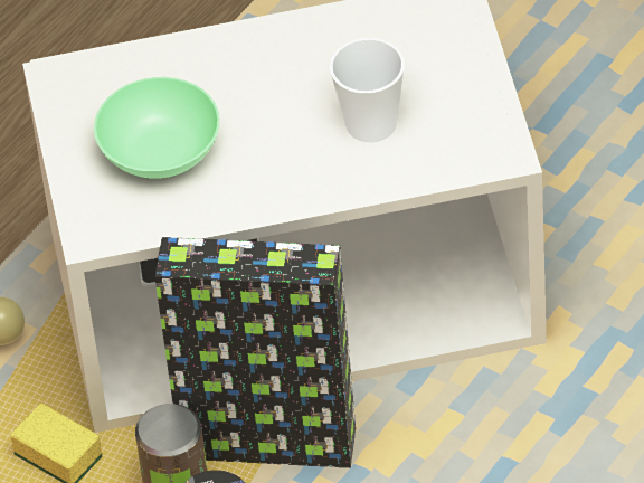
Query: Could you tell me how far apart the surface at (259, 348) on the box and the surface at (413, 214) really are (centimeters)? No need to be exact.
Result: approx 43 cm
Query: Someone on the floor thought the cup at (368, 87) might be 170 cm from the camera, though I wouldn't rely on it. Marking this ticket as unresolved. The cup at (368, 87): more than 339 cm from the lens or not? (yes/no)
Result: Yes.
